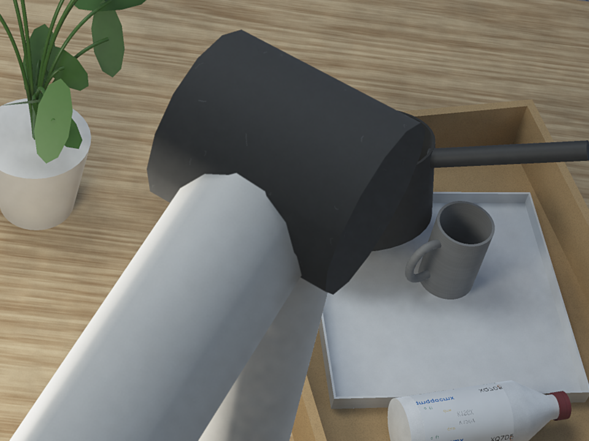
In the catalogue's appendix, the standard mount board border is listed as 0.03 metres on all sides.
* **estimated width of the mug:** 0.06 metres.
